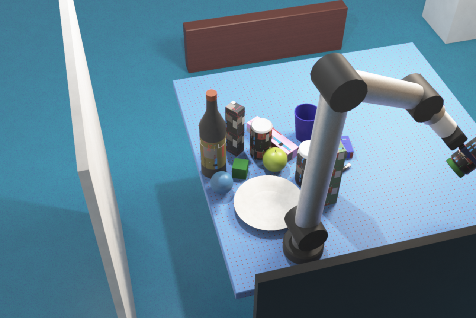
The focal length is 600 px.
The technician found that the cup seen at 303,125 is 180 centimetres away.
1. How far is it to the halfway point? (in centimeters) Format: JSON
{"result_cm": 90}
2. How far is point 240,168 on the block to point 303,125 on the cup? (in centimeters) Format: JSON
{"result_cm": 24}
